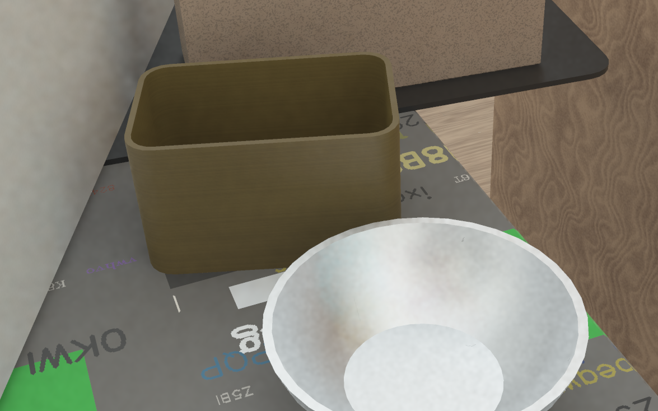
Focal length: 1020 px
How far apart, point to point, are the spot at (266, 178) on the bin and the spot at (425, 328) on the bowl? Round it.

roughly 8 cm

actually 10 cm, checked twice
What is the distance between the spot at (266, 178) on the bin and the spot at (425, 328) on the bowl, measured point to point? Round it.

10 cm

